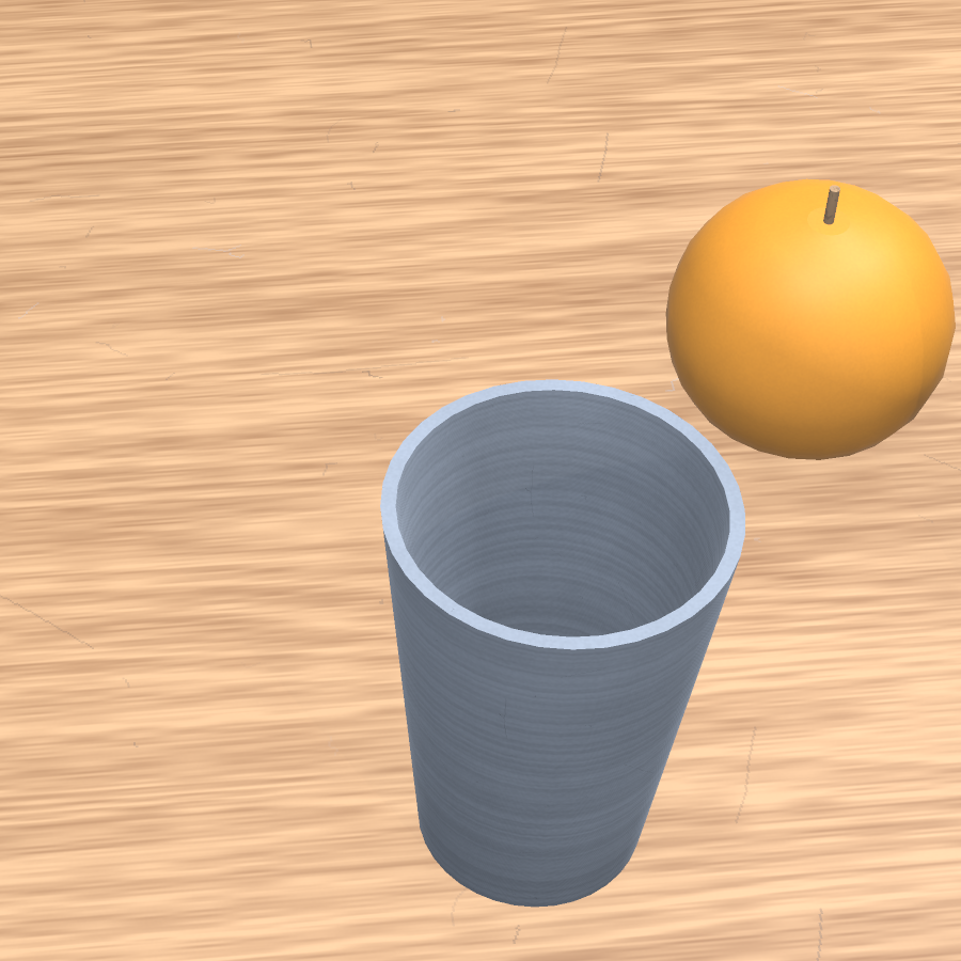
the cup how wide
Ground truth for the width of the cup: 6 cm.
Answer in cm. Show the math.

Physical size = 6.0 cm (given)
So the width is 6.0 cm.
